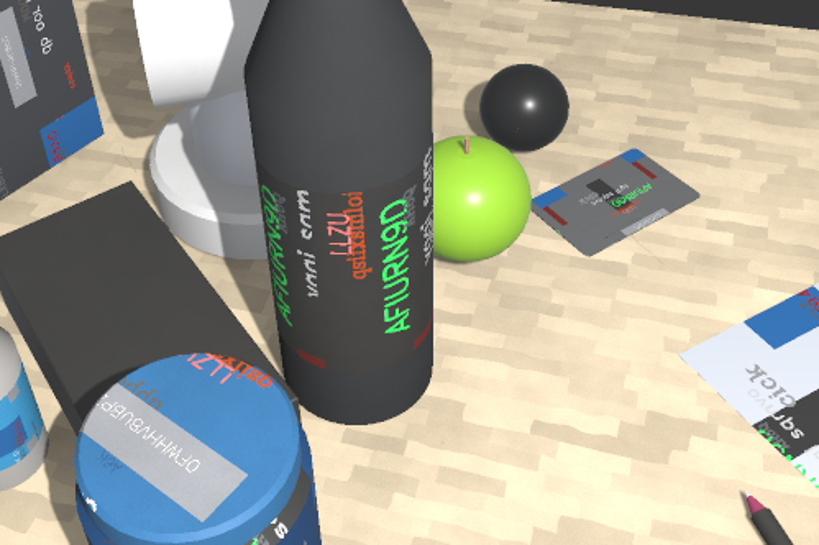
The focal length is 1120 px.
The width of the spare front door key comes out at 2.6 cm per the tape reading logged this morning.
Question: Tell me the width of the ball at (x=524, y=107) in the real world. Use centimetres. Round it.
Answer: 5 cm.

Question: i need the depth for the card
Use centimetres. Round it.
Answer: 64 cm.

